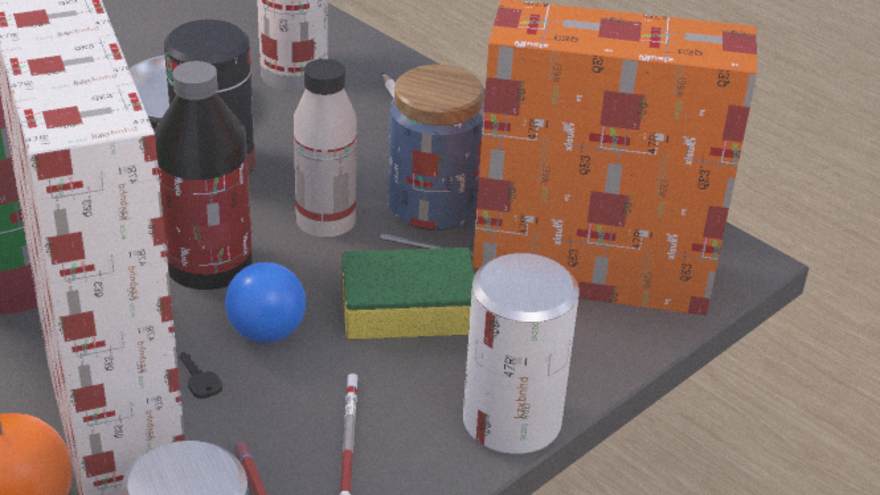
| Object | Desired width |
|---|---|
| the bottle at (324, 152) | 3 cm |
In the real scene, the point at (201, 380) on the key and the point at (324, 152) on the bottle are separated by 20.1 cm, point to point.
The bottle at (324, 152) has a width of 4.6 cm.
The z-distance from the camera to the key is 98.6 cm.
